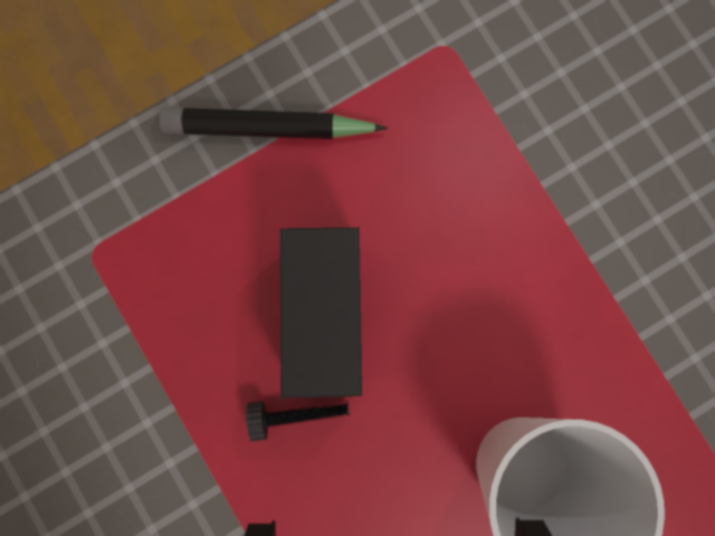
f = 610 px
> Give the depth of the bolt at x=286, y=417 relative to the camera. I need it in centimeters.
The bolt at x=286, y=417 sits about 38 cm away.
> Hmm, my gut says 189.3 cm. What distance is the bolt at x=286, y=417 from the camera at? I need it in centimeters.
The bolt at x=286, y=417 sits about 38 cm away.
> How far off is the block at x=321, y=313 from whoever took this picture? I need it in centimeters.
It's 33.2 cm away.
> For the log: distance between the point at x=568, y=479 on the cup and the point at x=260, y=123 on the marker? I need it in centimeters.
Roughly 29.9 cm in a straight line.
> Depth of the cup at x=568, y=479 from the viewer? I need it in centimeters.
38.5 cm or so.
